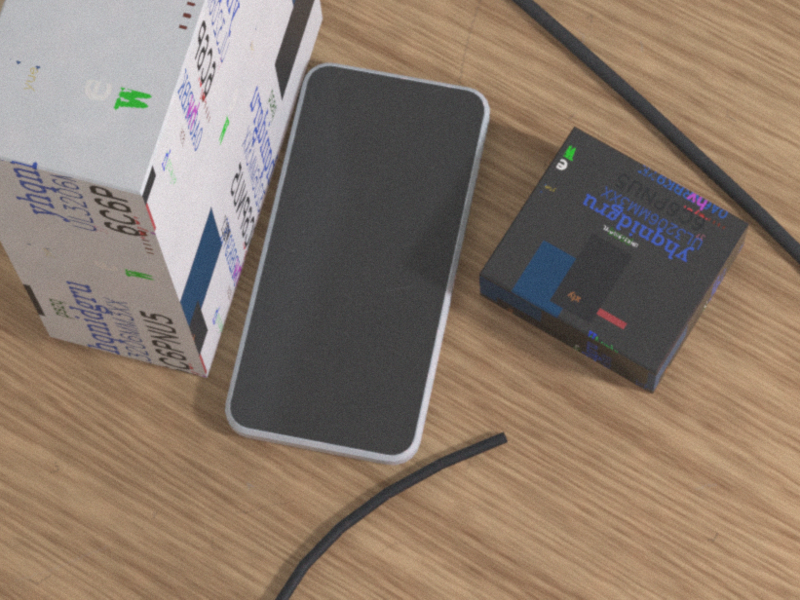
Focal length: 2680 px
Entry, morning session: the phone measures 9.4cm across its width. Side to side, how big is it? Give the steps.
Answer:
Actual size = 9.4 cm (as stated)
There's nothing to calculate: the width is 9.4 cm.
